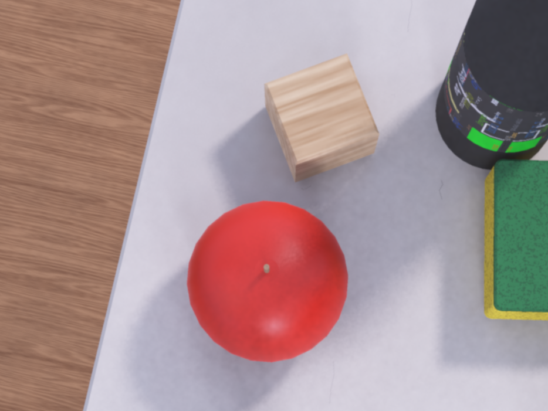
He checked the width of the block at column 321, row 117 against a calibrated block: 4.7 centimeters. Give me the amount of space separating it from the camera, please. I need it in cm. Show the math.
Real size = 4.7 cm, as given
Endpoints: (276, 134), (365, 101)
Apparent size = sqrt((365 - 276)^2 + (134 - 101)^2) = 95 px
Focal length ≈ 1420 px
Distance from the camera = focal length * real size / apparent size = 1420 * 4.7 / 95 = 70.3 cm
